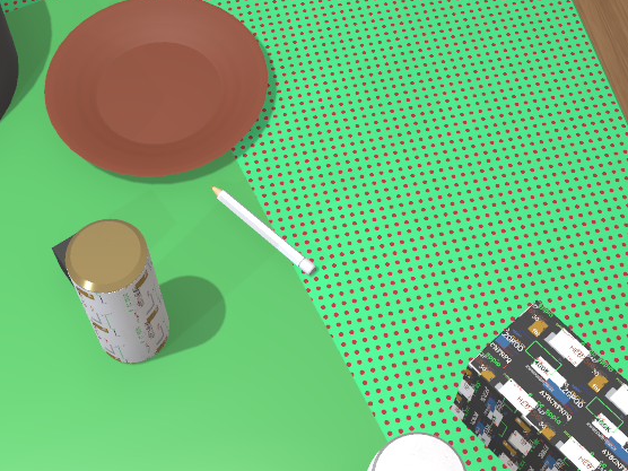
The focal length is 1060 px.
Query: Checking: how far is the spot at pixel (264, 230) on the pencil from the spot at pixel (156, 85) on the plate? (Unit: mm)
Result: 172 mm
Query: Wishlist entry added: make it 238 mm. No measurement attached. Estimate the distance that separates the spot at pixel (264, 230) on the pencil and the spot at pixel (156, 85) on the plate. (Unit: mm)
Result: 172 mm
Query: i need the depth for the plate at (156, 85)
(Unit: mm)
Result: 899 mm
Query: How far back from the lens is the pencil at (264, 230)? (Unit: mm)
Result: 829 mm
